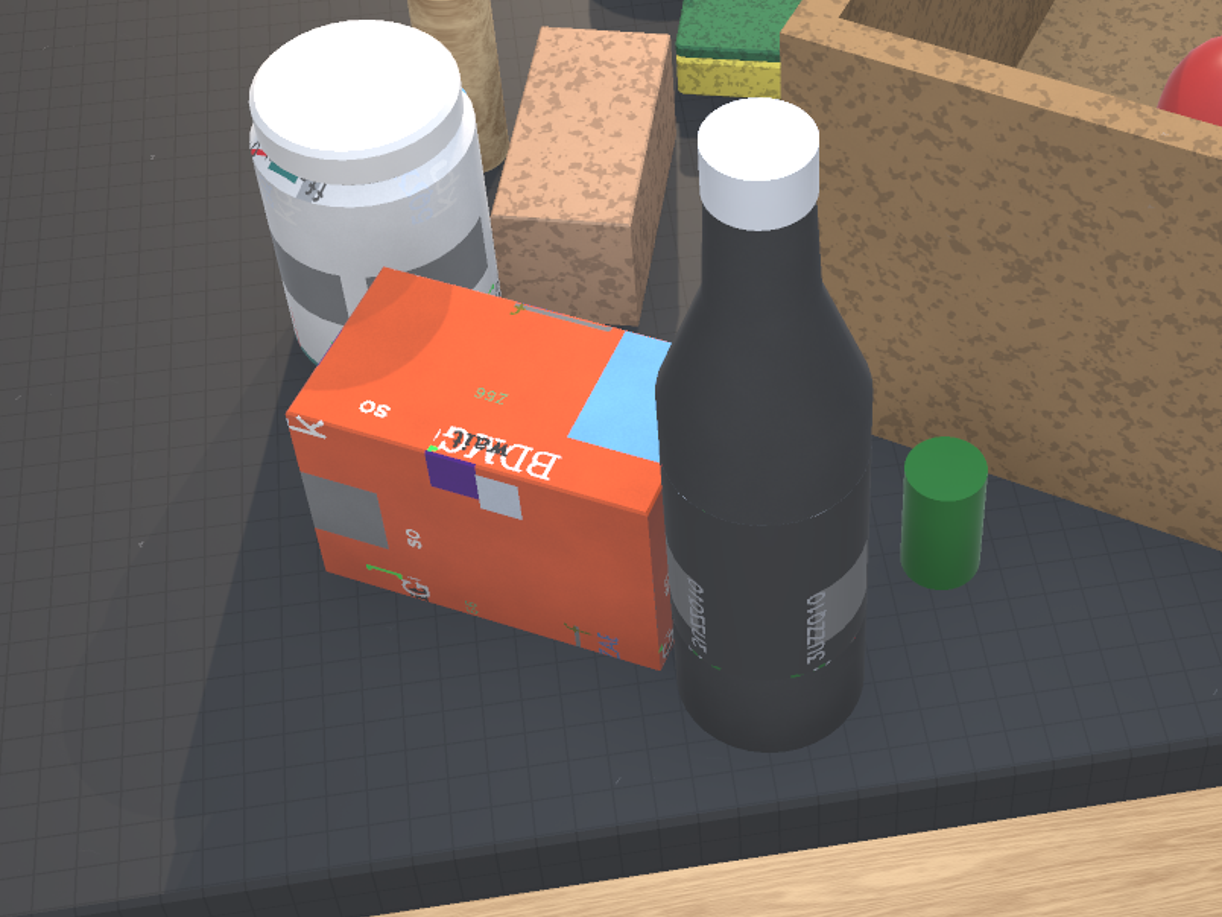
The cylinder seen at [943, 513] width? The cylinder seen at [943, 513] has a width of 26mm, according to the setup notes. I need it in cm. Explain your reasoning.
True size ≈ 2.6 cm (your figure)
So the width is 2.6 cm.
